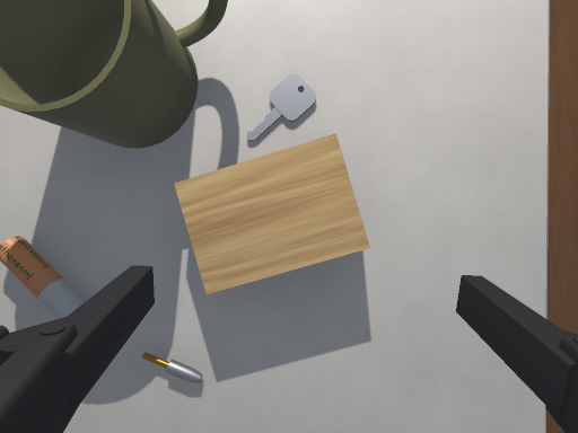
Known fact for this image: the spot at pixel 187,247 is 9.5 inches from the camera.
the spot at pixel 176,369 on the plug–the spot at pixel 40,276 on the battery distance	4 inches
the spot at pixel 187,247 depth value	9.5 inches
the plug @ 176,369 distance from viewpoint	9.2 inches
